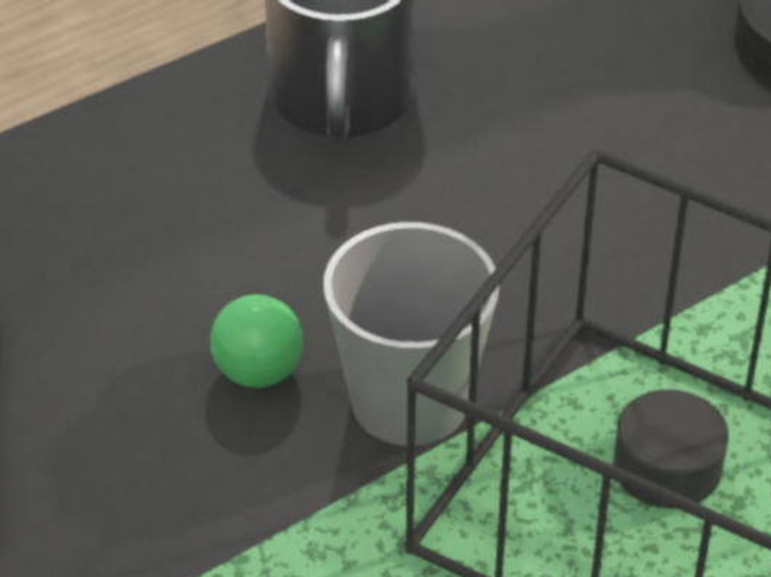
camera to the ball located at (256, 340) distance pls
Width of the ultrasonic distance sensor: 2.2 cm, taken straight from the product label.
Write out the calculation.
True size ≈ 4.1 cm
Edges: (211, 340), (301, 340)
Size in pixels = 301 - 211 = 90 px
Focal length ≈ 2330 px
Depth = focal length · true size / size in pixels = 2330 · 4.1 / 90 = 106.1 cm
